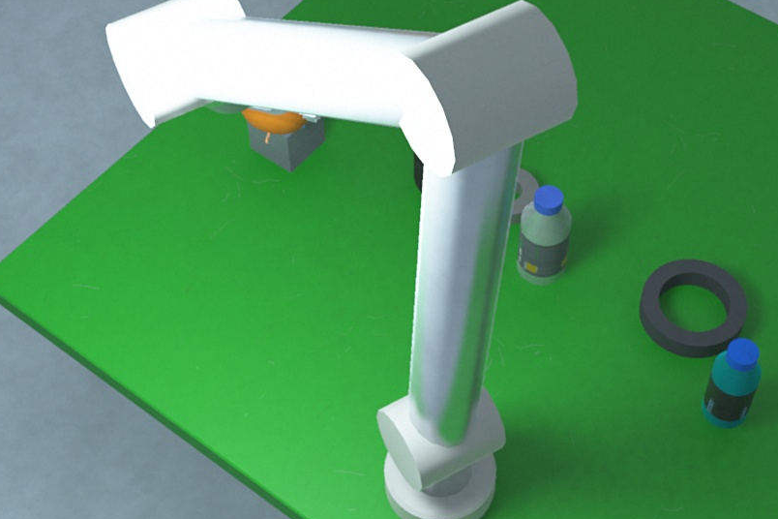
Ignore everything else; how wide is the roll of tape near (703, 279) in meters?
It's about 0.11 metres across.
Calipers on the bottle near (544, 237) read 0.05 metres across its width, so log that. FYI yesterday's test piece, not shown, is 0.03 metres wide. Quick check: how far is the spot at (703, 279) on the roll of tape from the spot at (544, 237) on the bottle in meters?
Straight line: 0.19 metres.
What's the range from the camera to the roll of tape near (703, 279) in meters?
The camera is 1.51 metres from the roll of tape near (703, 279).
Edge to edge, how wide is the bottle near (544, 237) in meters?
Based on your figure, 0.05 metres.
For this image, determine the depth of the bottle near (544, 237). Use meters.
The depth is 1.45 metres.
